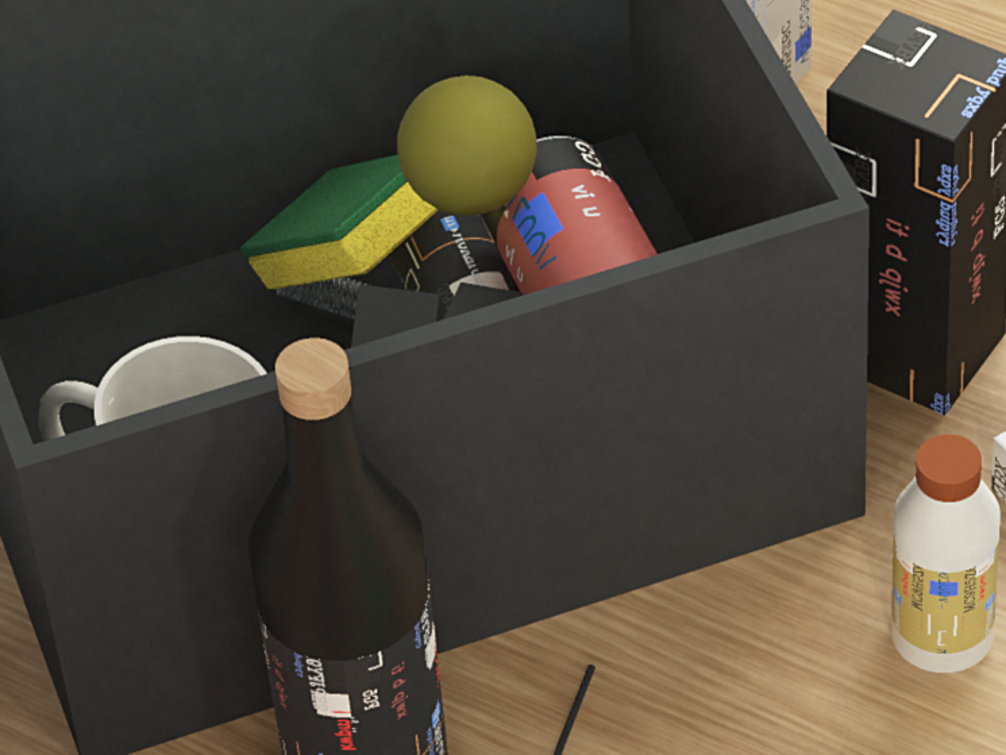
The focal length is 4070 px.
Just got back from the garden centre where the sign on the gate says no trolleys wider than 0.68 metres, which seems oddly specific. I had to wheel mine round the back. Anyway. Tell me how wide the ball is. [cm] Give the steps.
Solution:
Distance: about 192.8 cm
Endpoints: (397, 145), (535, 145)
Apparent size = 535 - 397 = 138 px
Real size = distance * apparent size / focal length = 192.8 * 138 / 4070 = 6.5 cm
